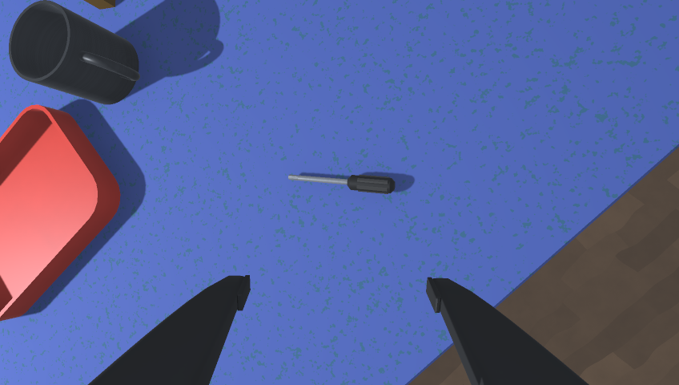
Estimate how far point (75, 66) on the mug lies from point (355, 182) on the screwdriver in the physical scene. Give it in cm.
29.1 centimetres
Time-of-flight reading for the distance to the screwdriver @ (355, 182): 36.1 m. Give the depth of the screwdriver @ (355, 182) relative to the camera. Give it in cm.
That 36.1 m doesn't fit this picture. I'd estimate 36.1 centimetres.
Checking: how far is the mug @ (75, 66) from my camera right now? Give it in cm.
39.1 centimetres
